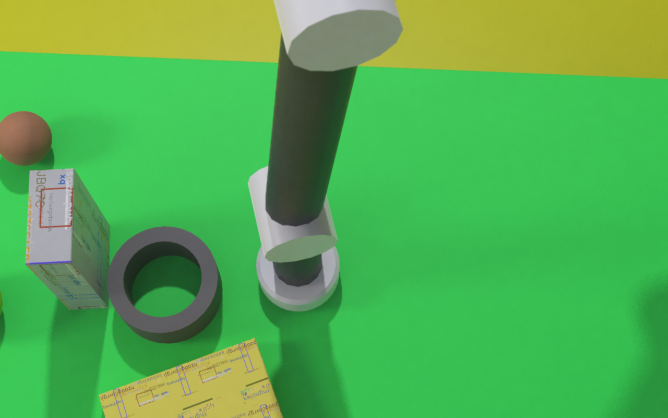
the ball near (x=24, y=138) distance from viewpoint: 1063 millimetres.
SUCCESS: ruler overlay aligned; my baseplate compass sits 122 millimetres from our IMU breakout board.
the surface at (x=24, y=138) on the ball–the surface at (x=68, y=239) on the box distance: 197 millimetres.
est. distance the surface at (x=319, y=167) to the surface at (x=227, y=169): 376 millimetres.
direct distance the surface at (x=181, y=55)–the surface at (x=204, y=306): 903 millimetres.
